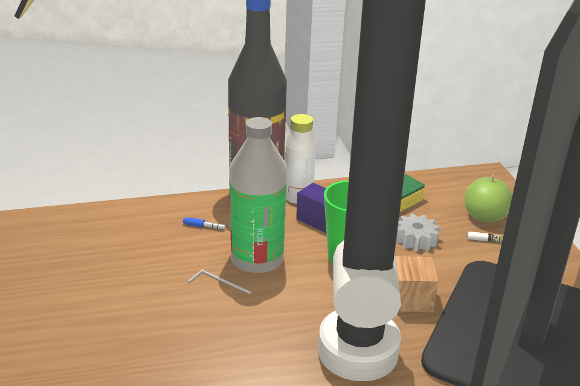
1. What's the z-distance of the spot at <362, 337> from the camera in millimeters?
803
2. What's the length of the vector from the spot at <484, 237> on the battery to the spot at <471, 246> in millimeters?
23
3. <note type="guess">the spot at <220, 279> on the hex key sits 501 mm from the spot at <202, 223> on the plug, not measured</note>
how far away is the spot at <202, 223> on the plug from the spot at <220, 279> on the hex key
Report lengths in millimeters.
114
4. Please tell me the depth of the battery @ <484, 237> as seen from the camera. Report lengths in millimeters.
1031
